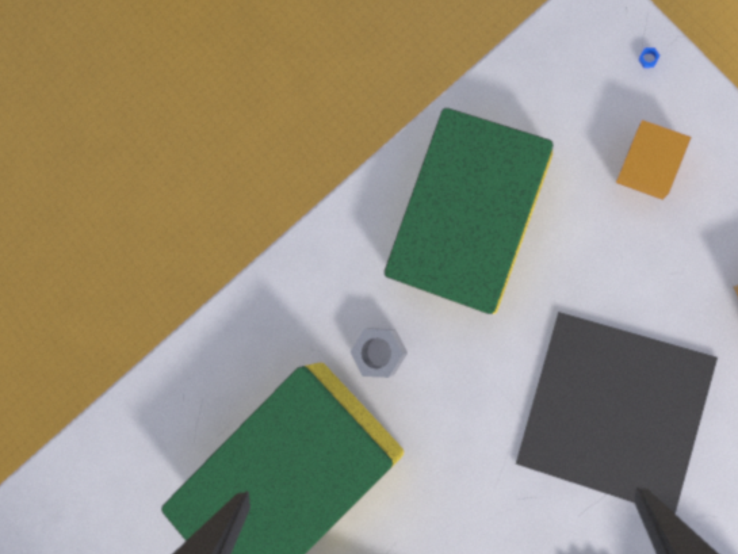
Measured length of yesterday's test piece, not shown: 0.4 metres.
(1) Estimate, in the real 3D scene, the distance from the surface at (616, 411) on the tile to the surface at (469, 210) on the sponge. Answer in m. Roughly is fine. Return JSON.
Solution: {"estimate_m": 0.13}
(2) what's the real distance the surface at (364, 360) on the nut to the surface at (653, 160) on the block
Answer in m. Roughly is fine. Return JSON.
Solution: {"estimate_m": 0.19}
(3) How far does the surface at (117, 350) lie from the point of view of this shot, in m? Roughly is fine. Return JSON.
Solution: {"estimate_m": 1.39}
